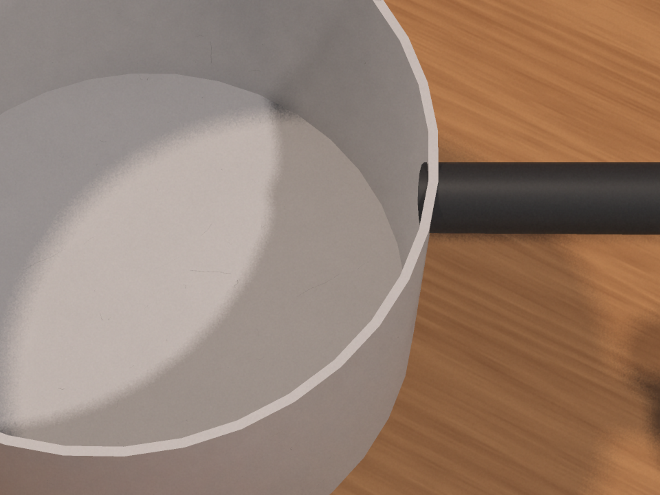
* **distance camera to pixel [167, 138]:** 0.786 meters
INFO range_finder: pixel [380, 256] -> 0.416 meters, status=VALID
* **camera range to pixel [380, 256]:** 0.416 meters
